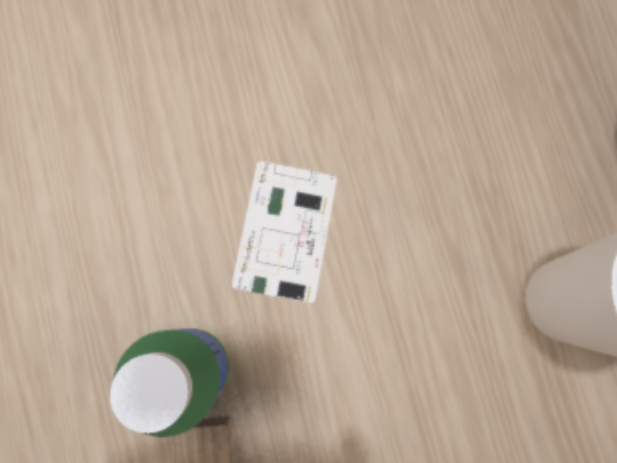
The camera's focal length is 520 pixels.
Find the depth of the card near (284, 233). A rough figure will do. Estimated at 34 cm.
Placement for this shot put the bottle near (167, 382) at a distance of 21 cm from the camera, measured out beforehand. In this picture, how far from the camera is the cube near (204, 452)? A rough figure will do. 29 cm.
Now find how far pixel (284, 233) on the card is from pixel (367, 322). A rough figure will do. 8 cm
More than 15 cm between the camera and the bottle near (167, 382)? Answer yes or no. Yes
